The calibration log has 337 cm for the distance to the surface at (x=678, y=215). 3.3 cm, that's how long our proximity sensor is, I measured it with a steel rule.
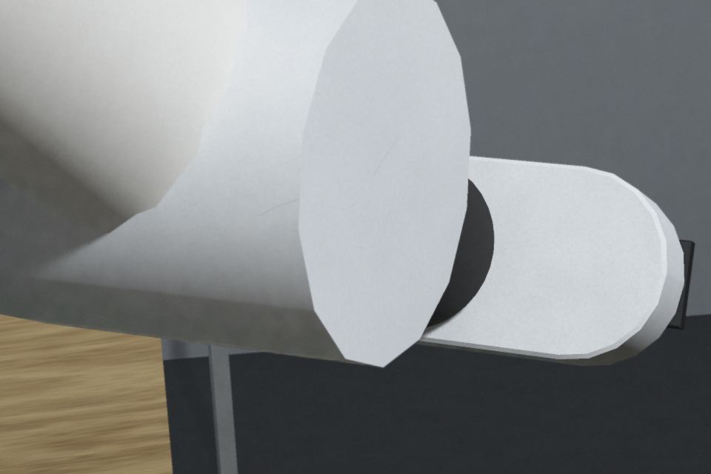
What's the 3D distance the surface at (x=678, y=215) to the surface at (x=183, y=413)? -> Roughly 99.5 cm
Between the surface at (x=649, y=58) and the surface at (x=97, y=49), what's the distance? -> Roughly 310.6 cm
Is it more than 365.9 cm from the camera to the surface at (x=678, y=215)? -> No
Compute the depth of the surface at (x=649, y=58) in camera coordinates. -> Roughly 328.1 cm
